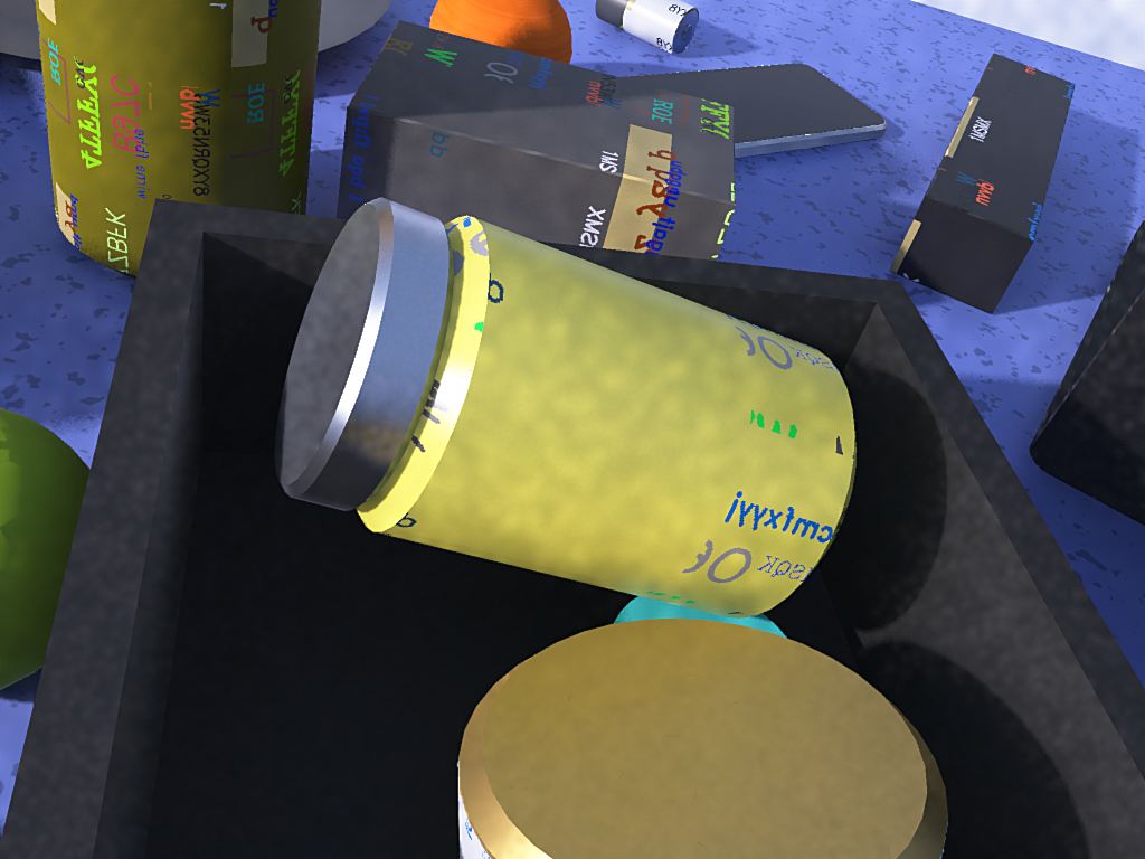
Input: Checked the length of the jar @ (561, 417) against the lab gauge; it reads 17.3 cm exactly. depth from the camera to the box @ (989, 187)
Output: That's 65.6 cm.
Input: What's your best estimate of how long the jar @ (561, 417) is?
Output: 17.3 cm end to end.
